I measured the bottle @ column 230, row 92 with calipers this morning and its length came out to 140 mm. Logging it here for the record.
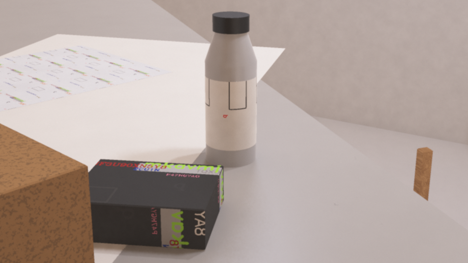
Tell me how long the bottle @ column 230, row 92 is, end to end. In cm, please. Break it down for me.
Real size ≈ 14.0 cm, as given
No estimate is needed, so the answer is 14.0 cm.
